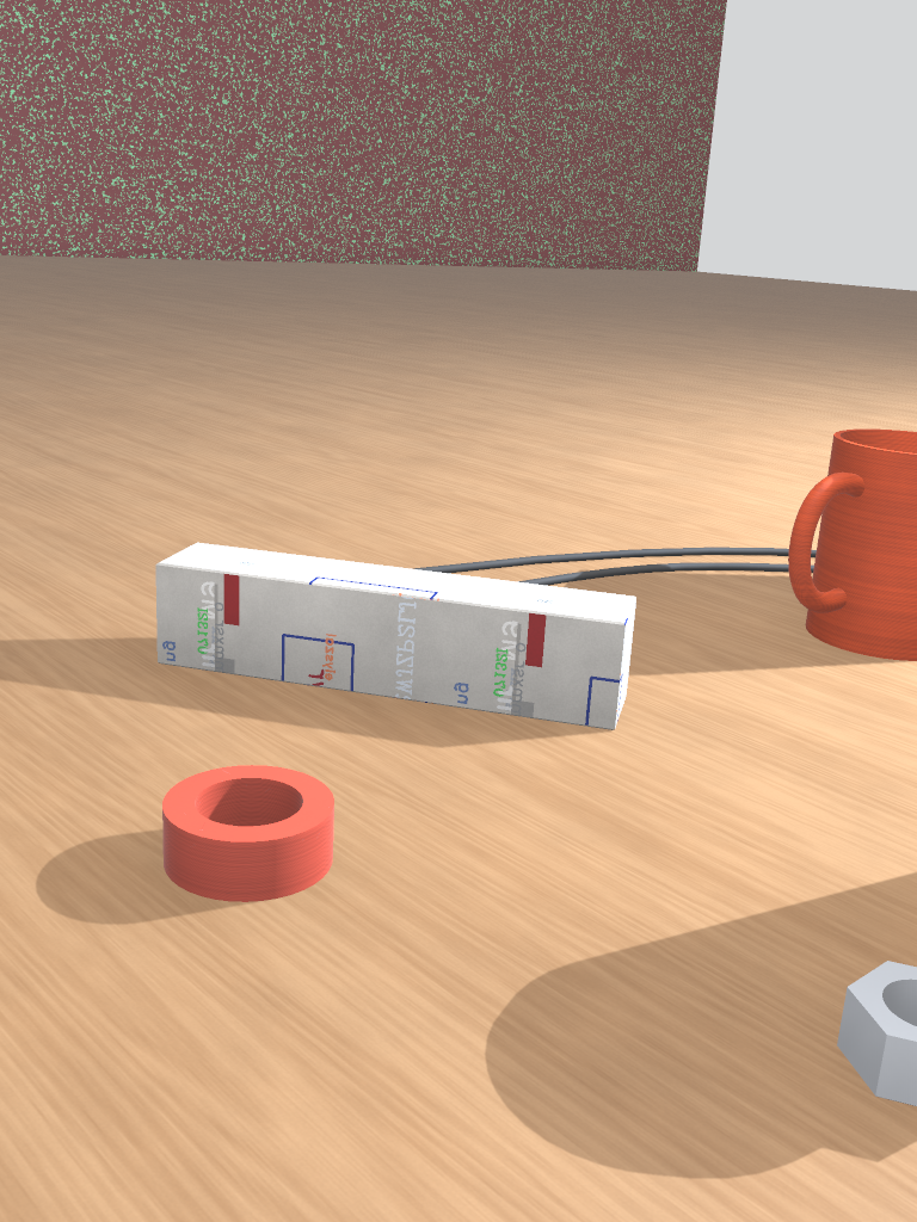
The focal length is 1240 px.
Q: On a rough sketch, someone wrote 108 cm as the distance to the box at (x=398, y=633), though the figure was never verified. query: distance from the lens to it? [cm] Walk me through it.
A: Real size ≈ 5.5 cm
Edge pixels: (382, 696), (398, 567)
Apparent size = √((398 - 382)² + (696 - 567)²) = 130 px
Depth = focal length · real size / apparent size = 1240 · 5.5 / 130 = 52.5 cm
